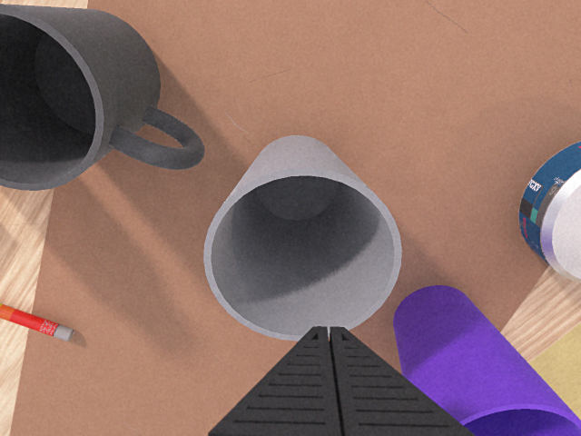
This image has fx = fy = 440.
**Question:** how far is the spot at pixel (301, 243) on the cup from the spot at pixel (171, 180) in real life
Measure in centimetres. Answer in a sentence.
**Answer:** In the real scene, the spot at pixel (301, 243) on the cup and the spot at pixel (171, 180) are separated by 9 centimetres, point to point.

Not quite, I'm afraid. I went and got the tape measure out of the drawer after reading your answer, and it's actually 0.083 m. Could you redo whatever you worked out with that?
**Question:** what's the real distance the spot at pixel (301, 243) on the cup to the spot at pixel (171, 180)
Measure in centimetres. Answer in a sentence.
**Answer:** In the real scene, the spot at pixel (301, 243) on the cup and the spot at pixel (171, 180) are separated by 8.3 centimetres, point to point.

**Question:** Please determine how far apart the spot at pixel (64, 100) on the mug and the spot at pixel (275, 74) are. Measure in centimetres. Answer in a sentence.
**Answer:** A straight line from the spot at pixel (64, 100) on the mug to the spot at pixel (275, 74) would be 11 centimetres long.

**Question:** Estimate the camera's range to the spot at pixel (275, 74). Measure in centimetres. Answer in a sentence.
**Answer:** The spot at pixel (275, 74) sits 22.5 centimetres from the camera.

